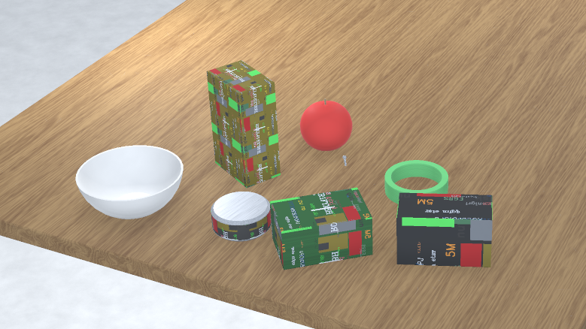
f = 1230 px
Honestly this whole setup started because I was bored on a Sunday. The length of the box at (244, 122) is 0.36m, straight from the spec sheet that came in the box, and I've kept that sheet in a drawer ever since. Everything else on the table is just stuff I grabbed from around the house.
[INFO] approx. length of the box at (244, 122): 0.36m.
